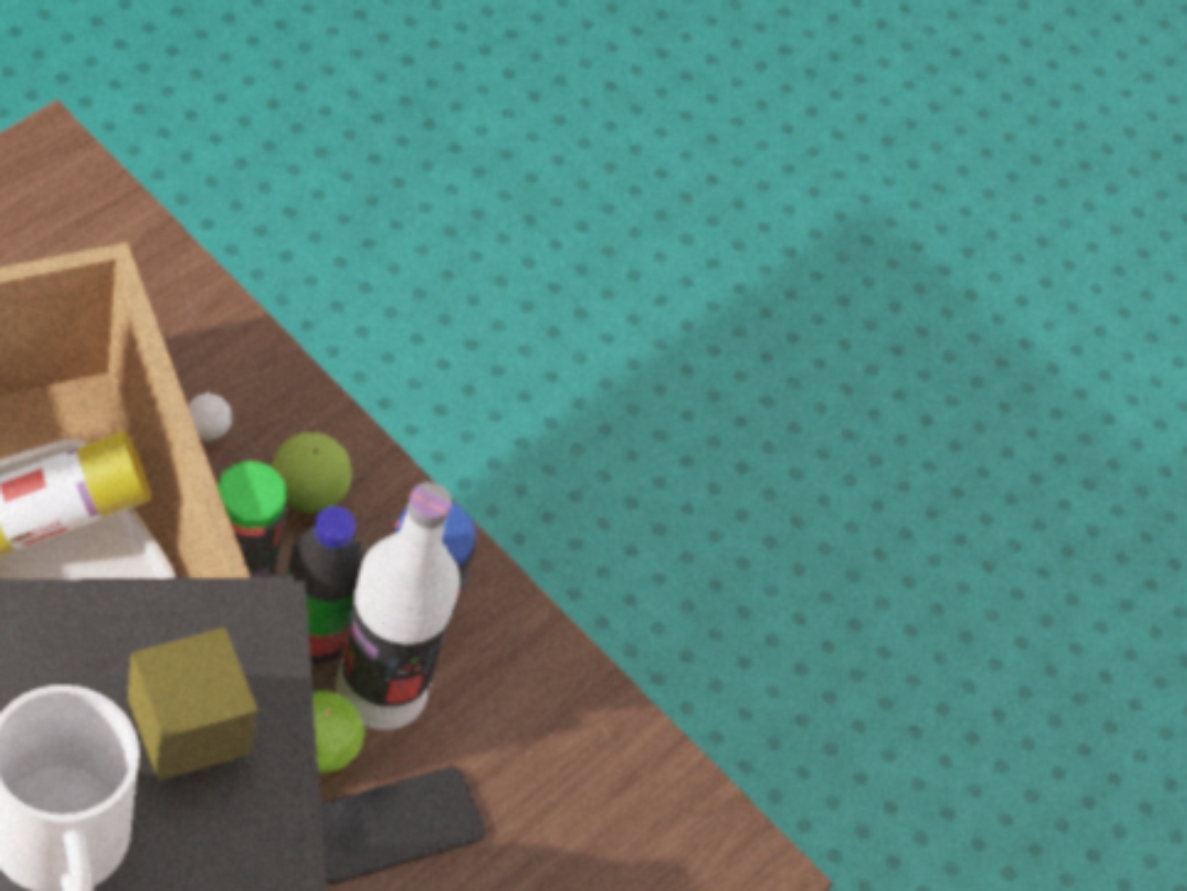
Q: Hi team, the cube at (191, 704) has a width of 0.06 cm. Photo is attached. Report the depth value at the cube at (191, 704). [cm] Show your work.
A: 0.06 cm can't be right, so I'll go by the picture.
Actual size ~ 6.4 cm
Endpoints: (136, 718), (248, 687)
Apparent size = sqrt((248 - 136)**2 + (718 - 687)**2) = 116 px
Focal length ~ 2750 px
Depth = focal length * actual size / apparent size = 2750 * 6.4 / 116 = 151.7 cm
